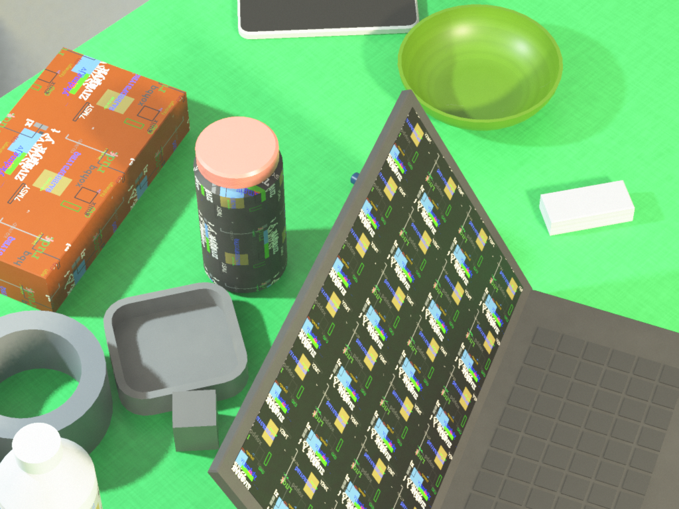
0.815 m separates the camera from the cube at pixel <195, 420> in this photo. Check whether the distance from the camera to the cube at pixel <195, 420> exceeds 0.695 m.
Yep.
